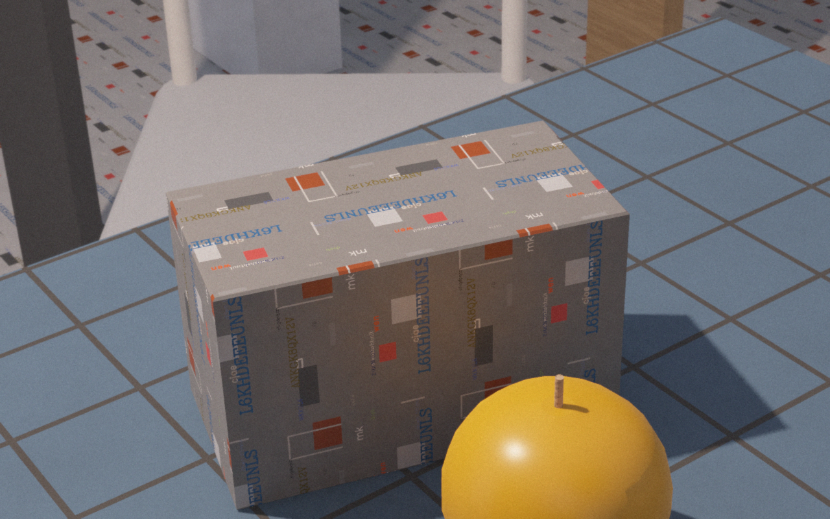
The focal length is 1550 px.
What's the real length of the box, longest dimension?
~0.153 meters
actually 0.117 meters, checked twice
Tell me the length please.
0.117 meters
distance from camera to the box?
~0.369 meters
